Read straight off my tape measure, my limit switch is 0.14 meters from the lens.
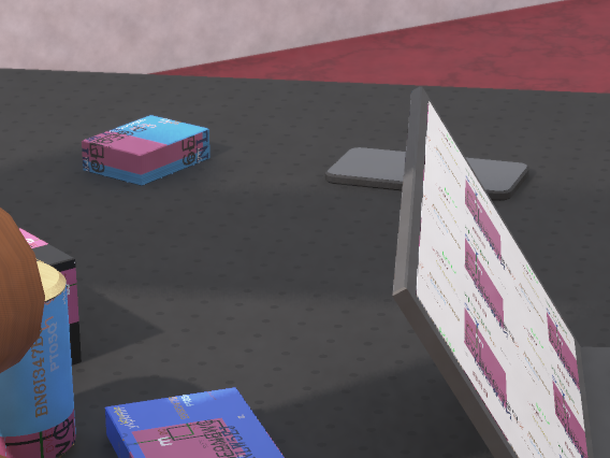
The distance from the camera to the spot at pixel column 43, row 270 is 1.22 meters.
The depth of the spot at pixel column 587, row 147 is 1.76 meters.
